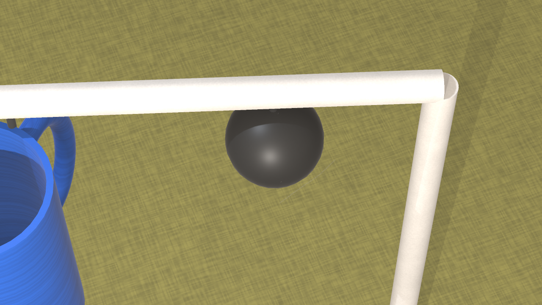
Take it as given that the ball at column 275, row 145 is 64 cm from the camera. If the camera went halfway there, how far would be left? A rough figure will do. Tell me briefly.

It works out to 32 cm.

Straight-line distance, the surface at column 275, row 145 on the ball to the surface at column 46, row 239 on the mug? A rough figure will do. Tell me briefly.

It comes to 10 cm.

